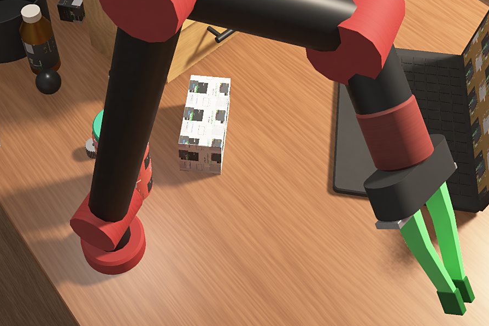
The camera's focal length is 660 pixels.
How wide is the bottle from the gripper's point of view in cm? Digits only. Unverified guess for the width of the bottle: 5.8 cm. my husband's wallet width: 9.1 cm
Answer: 5.1
